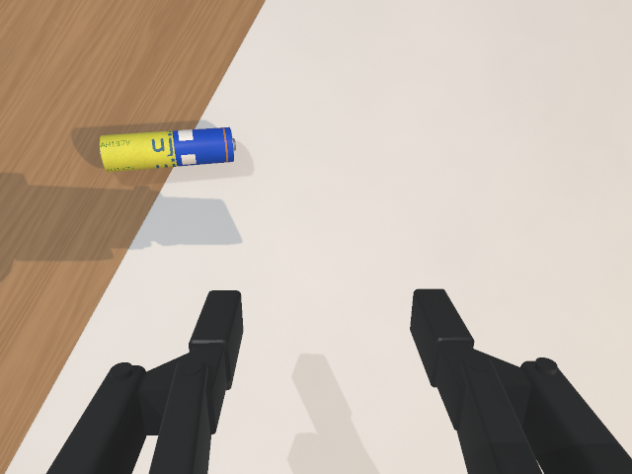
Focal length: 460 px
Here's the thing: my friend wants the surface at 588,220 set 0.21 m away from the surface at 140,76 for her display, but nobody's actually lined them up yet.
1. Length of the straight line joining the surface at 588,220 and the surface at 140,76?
0.225 m
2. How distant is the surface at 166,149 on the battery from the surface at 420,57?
0.13 m
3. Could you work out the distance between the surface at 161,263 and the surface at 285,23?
0.122 m
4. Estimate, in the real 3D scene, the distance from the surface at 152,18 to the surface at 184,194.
0.078 m
